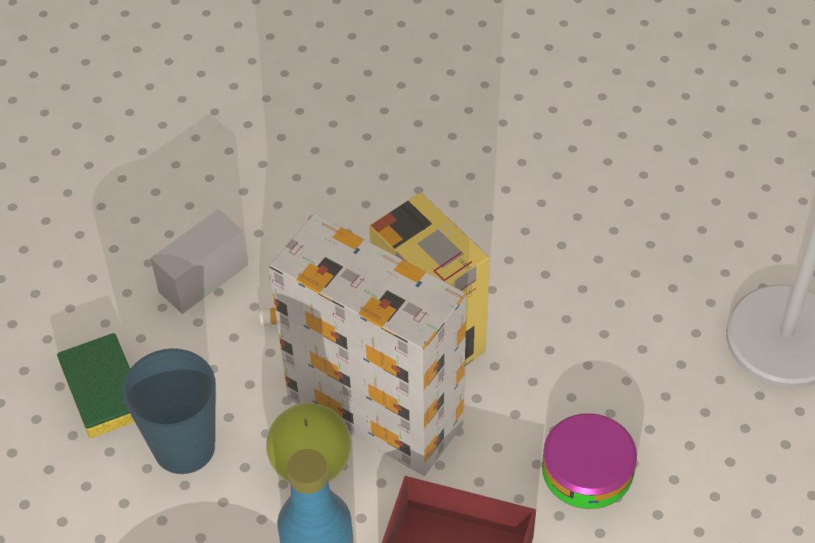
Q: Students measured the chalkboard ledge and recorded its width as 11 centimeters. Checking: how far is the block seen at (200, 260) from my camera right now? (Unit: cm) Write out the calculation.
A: Physical span ≈ 10.2 cm
Edges: (158, 291), (242, 229)
Span in the image = √((242 - 158)² + (291 - 229)²) = 104 px
Focal length ≈ 1680 px
Distance = focal length · physical span / span in the image = 1680 · 10.2 / 104 = 164.8 cm
